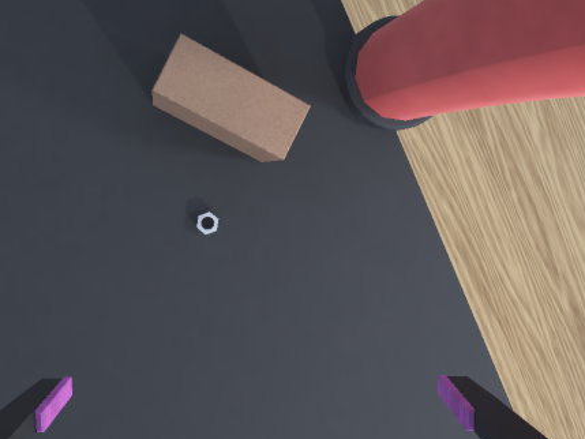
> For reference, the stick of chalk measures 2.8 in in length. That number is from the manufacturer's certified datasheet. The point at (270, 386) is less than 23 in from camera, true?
yes
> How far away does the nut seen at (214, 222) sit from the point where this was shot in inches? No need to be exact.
~17 in
